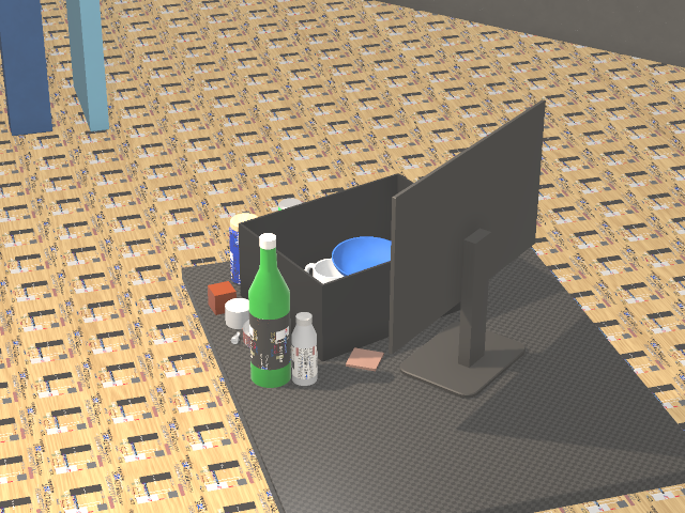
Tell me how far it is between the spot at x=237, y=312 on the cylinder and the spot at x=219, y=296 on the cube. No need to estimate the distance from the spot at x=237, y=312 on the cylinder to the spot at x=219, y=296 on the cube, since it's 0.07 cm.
That 0.07 cm doesn't fit this picture. I'd estimate 0.07 m.
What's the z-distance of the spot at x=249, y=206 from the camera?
5.19 m
